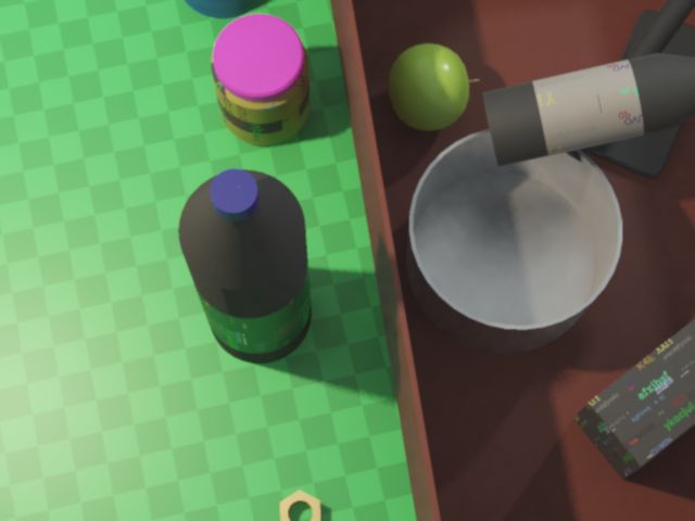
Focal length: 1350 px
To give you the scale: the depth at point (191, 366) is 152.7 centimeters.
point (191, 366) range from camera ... 152.7 centimeters
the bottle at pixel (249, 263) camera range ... 120.7 centimeters
